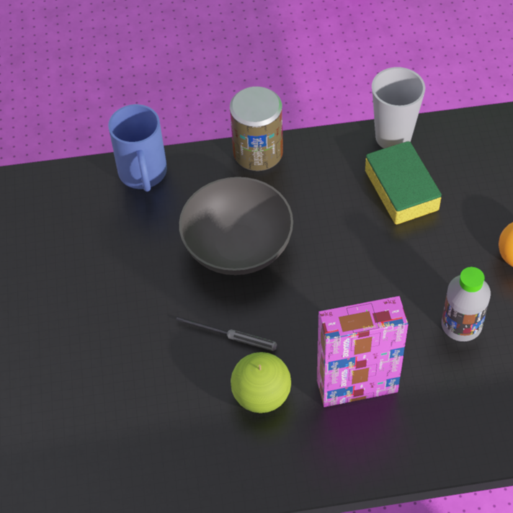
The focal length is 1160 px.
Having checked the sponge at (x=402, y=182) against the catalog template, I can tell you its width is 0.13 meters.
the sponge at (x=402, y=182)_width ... 0.13 meters
